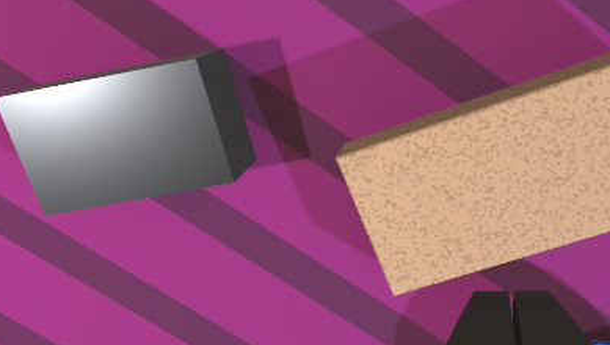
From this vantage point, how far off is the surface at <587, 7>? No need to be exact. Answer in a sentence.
It's about 0.23 m away.
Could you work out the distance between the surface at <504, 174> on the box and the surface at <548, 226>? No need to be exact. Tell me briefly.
Just about 0.03 m.
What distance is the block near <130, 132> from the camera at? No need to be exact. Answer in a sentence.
I'd estimate 0.25 m.
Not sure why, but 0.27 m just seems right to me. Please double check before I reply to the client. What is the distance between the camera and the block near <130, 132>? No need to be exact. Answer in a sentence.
I'd estimate 0.25 m.
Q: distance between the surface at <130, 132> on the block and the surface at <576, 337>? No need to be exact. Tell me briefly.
Roughly 0.19 m.
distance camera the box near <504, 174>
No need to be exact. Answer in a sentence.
The box near <504, 174> sits about 0.24 m away.
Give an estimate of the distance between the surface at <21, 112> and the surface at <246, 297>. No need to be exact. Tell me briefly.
Roughly 0.11 m.
